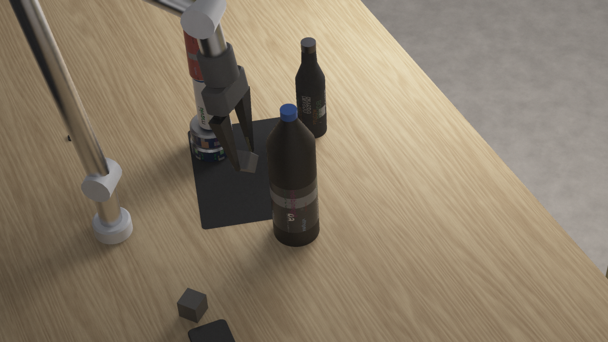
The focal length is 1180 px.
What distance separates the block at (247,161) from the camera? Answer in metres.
approx. 2 meters
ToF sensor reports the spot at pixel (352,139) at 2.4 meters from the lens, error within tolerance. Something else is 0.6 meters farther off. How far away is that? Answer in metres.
3 meters
